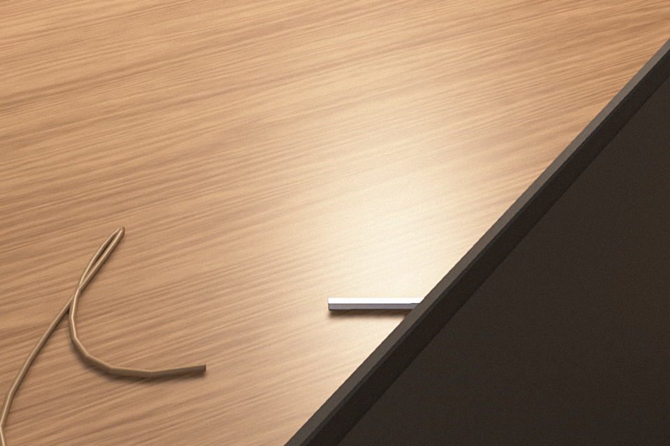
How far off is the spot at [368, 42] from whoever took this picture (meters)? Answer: 0.901 metres
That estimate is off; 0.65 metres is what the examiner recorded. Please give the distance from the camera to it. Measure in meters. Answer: 0.65 metres
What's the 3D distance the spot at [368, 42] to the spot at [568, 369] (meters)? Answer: 0.393 metres
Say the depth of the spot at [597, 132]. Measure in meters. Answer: 0.309 metres
